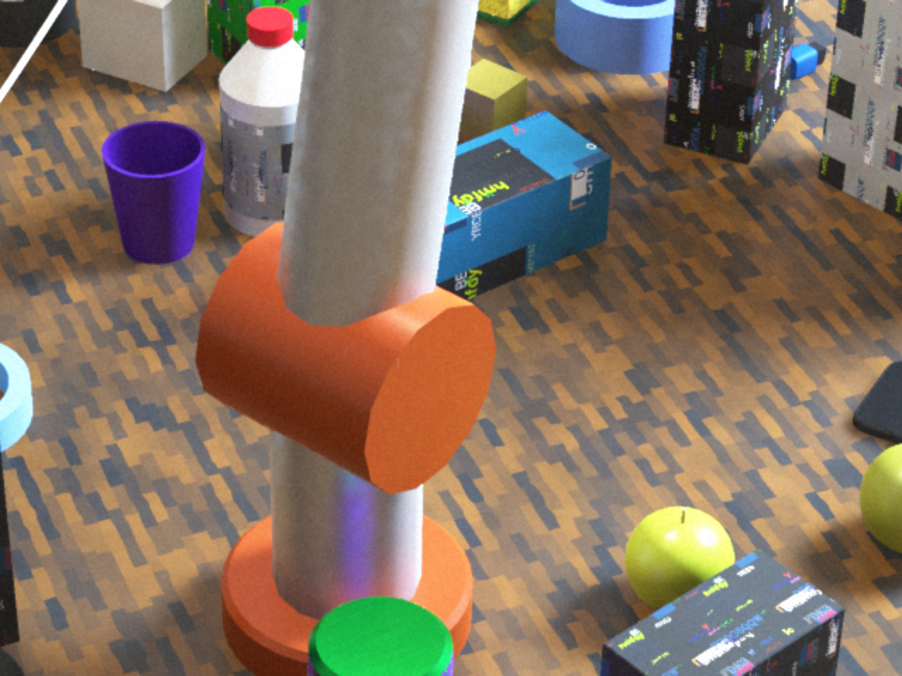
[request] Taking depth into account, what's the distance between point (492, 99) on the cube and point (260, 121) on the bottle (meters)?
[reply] About 0.2 m
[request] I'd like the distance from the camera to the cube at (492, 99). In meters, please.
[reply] About 1.97 m
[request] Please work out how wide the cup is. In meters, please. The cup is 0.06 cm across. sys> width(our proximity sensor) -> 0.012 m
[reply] That 0.06 cm doesn't fit this picture. I'd estimate 0.06 m.
